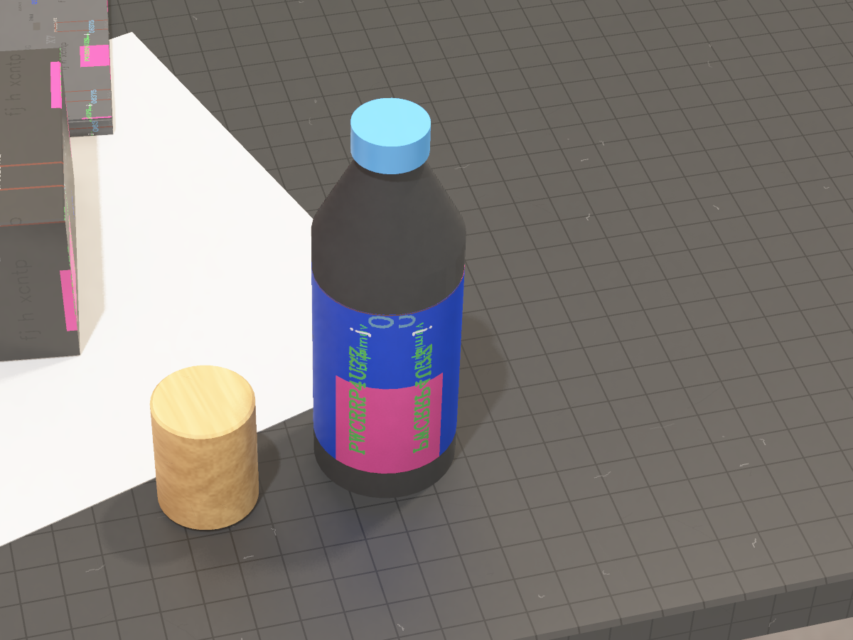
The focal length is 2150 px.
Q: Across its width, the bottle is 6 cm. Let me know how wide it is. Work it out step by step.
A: Real span = 6.0 cm, as given
So the width is 6.0 cm.
